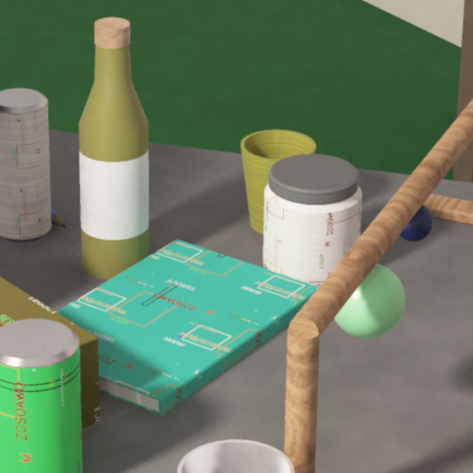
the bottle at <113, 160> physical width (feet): 0.2
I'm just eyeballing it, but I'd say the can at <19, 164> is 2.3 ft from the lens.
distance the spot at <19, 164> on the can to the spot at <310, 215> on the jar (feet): 0.9
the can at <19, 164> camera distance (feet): 5.8
